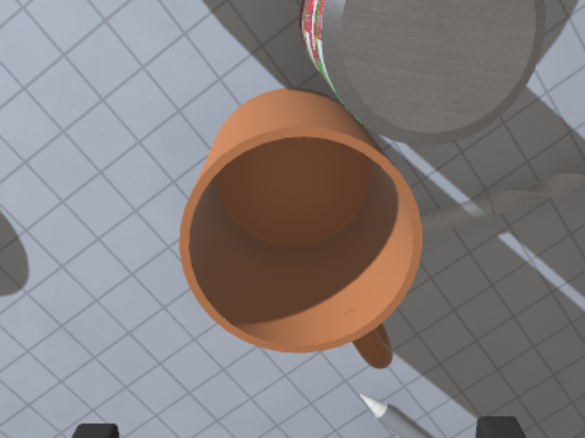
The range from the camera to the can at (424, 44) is 13.7 cm.
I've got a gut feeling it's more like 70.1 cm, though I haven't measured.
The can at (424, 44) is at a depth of 13.7 cm.
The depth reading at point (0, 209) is 28.6 cm.
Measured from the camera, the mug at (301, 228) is 28.9 cm away.
